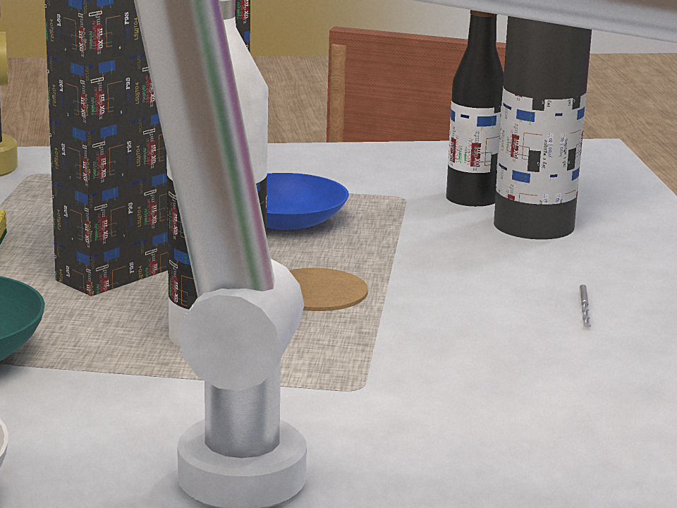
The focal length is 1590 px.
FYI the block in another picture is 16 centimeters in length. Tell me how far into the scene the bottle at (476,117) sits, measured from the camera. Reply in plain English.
The bottle at (476,117) has a depth from the camera of 176.4 centimeters.
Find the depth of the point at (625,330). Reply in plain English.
The camera is separated from the point at (625,330) by 149 centimeters.
